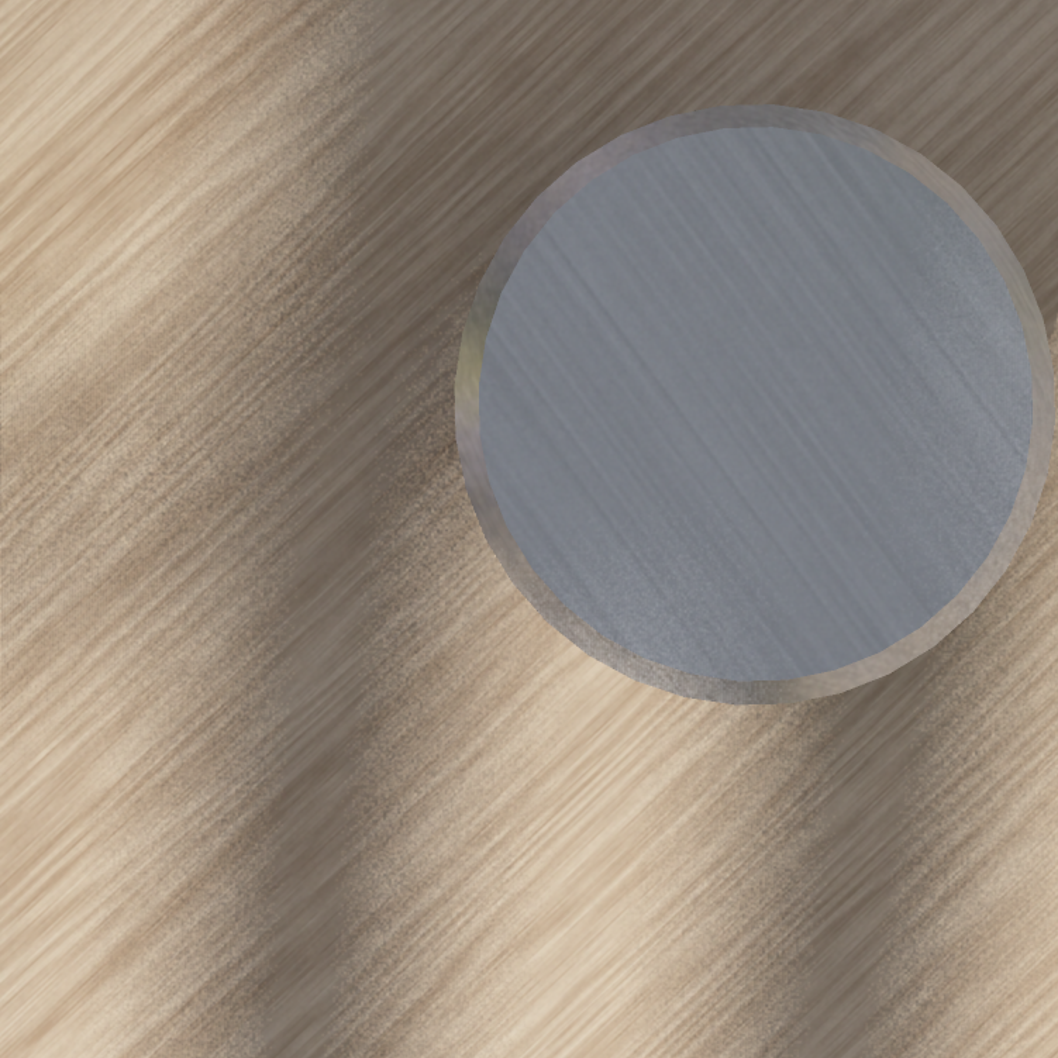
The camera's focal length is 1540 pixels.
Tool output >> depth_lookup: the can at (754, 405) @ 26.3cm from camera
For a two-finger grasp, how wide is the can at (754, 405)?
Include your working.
Depth = 26.3 cm (given)
Endpoints: (455, 404), (1054, 404)
Apparent size = 1054 - 455 = 599 px
Real size = depth * apparent size / focal length = 26.3 * 599 / 1540 = 10.2 cm
